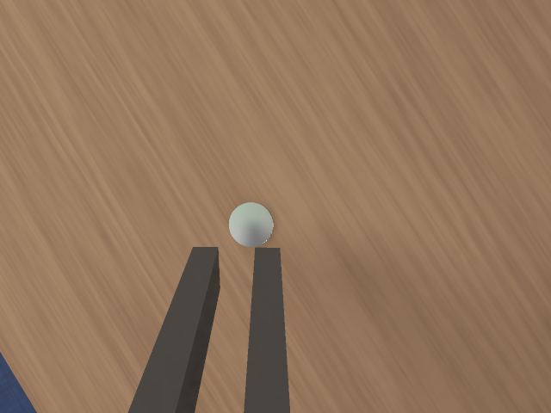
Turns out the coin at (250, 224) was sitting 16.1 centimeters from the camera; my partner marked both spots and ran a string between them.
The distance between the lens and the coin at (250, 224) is 16.1 centimeters.
